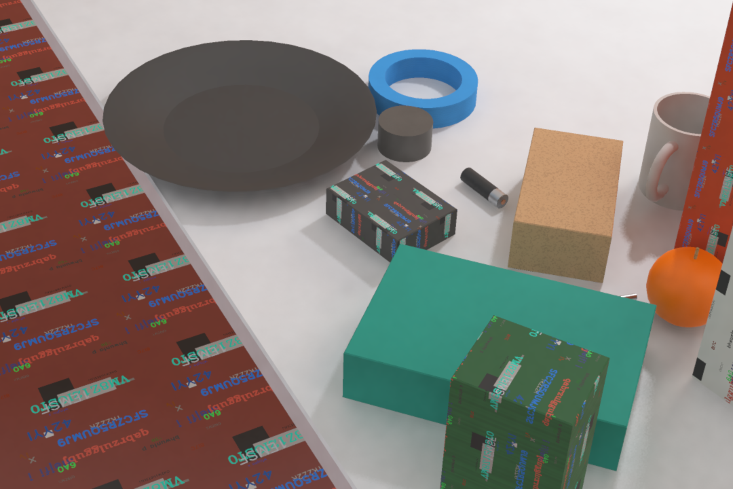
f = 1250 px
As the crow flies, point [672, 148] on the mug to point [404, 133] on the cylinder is 0.239 m.
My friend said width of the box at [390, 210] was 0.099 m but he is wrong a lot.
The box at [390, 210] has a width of 0.098 m.
